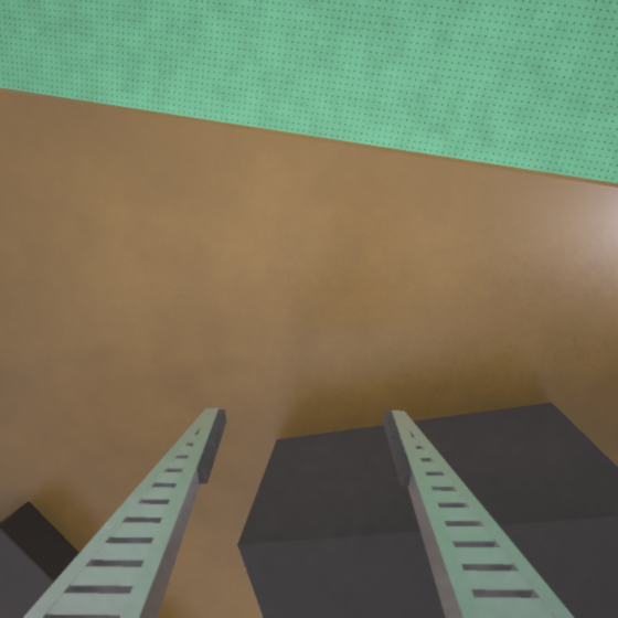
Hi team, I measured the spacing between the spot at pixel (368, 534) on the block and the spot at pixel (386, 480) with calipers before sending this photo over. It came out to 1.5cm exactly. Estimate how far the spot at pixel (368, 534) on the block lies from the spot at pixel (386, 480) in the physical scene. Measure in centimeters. 1.5cm
